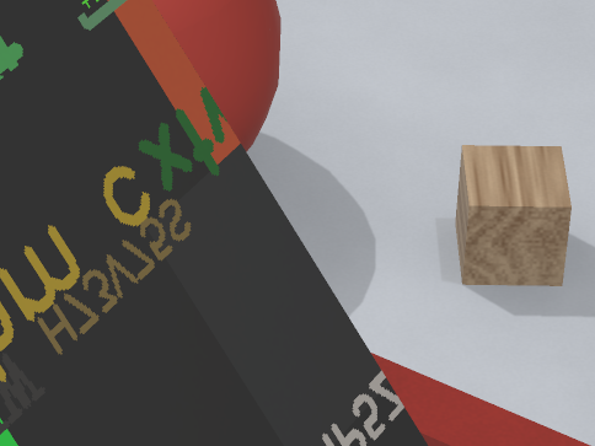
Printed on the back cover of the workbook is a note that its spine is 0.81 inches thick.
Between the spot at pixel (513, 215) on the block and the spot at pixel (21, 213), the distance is 10.7 inches.
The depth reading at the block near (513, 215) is 22.1 inches.
